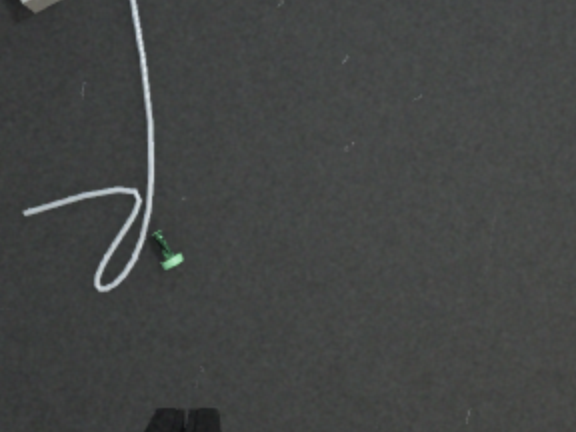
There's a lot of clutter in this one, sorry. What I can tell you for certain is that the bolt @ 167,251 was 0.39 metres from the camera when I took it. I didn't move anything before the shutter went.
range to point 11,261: 0.391 metres
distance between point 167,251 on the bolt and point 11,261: 0.115 metres
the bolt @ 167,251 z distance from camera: 0.39 metres
